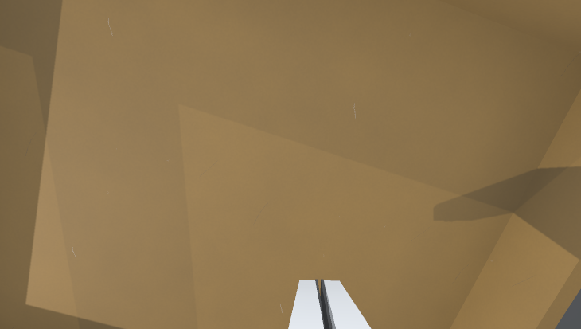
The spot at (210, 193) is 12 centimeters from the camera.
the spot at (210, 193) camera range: 12 centimeters
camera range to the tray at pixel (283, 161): 11.7 centimeters
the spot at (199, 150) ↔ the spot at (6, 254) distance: 10 centimeters
